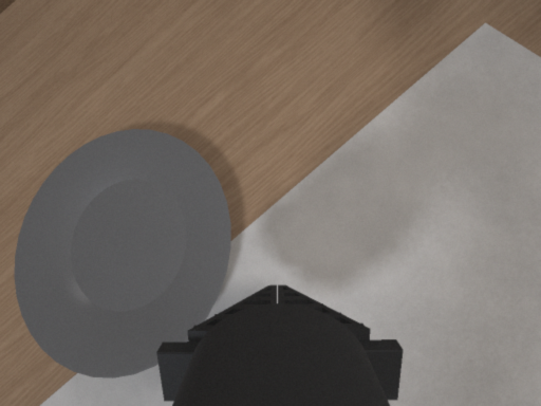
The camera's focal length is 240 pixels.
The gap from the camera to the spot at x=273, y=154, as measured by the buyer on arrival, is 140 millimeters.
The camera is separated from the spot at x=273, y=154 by 140 millimeters.
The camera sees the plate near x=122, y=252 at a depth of 140 millimeters.
